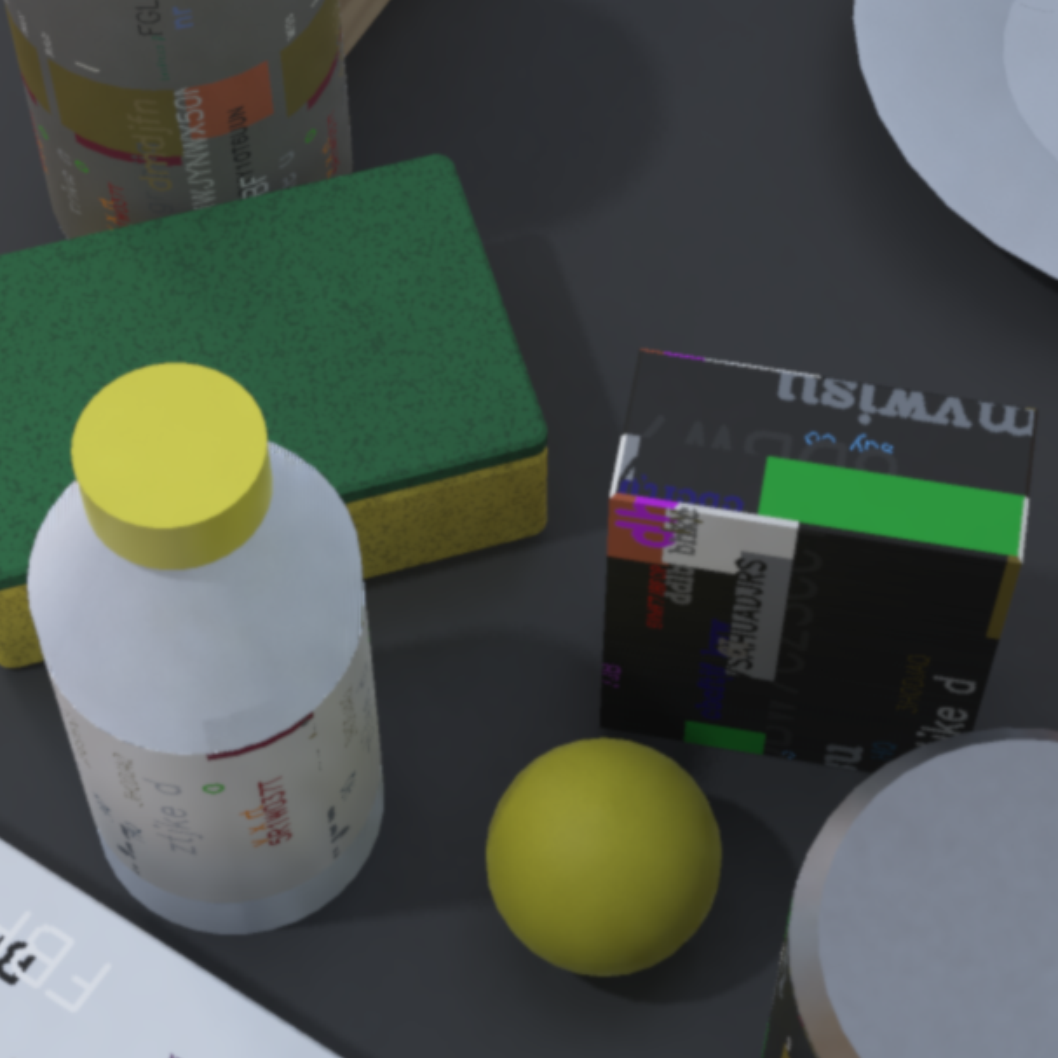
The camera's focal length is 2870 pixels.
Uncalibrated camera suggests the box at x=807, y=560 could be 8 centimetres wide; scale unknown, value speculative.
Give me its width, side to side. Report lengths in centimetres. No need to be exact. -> 7
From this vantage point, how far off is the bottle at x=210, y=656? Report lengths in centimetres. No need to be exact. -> 46
